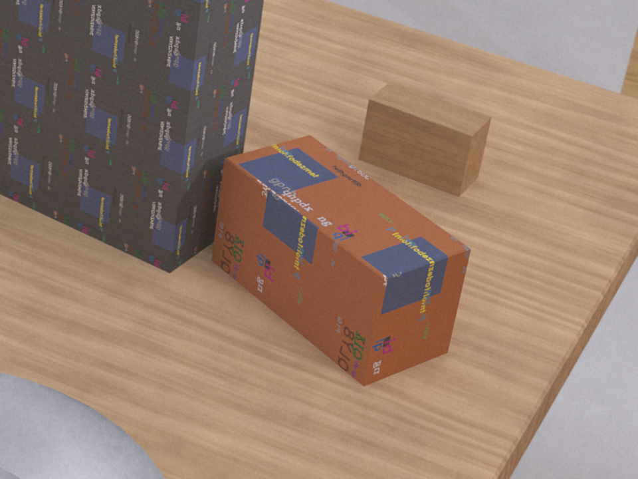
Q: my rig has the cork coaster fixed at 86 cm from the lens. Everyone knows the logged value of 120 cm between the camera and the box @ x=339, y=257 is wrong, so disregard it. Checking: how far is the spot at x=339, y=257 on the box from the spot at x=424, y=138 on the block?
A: 21 cm.
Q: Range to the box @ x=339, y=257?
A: 87 cm.
